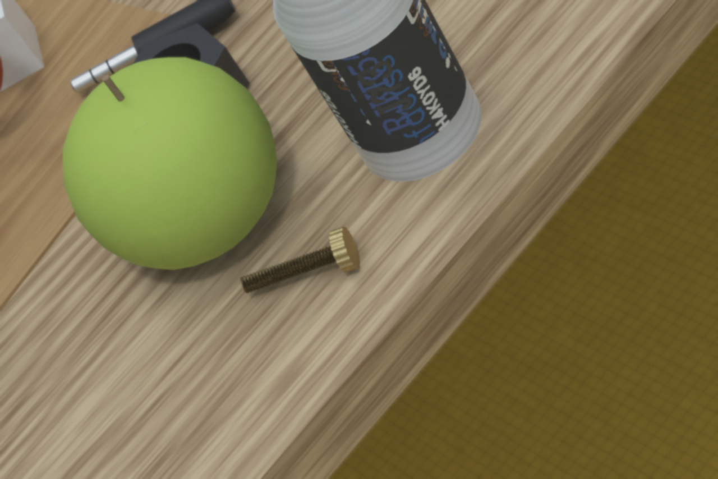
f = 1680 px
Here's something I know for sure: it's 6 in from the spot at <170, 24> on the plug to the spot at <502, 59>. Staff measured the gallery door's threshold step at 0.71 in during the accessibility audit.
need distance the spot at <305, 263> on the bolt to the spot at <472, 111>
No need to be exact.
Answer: Straight line: 3 in.
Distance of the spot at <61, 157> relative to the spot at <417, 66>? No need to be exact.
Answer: I get 8 in.
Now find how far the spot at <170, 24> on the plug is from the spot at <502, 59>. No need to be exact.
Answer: I get 6 in.
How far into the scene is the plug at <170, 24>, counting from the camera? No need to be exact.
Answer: It's 27 in away.
